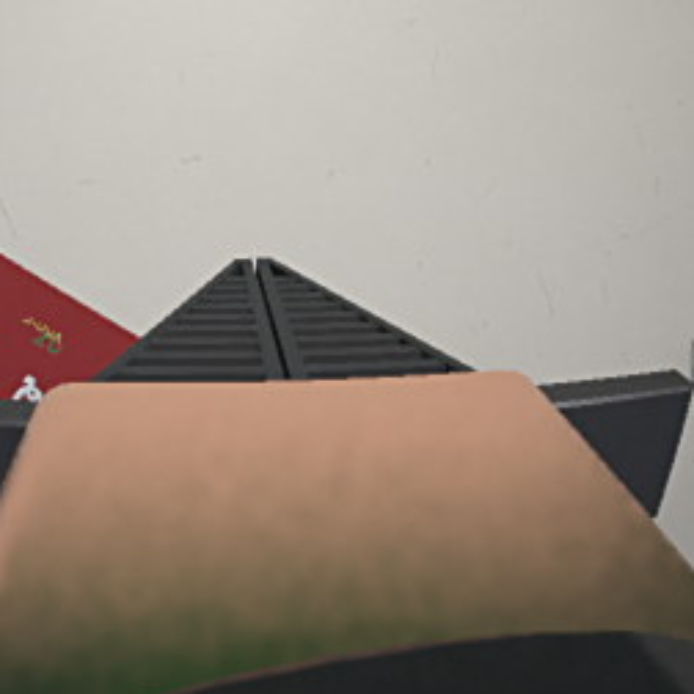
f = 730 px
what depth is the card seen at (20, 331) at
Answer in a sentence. The range from the camera to the card seen at (20, 331) is 272 mm.
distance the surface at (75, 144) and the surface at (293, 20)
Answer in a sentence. In the real scene, the surface at (75, 144) and the surface at (293, 20) are separated by 104 mm, point to point.
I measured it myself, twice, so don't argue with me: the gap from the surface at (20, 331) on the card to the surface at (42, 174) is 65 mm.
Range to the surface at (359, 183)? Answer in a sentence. The distance from the camera to the surface at (359, 183) is 301 mm.
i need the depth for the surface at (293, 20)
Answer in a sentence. Relative to the camera, the surface at (293, 20) sits at a depth of 278 mm.
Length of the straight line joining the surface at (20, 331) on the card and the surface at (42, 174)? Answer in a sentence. Measured point to point, the surface at (20, 331) on the card and the surface at (42, 174) are 65 mm apart.
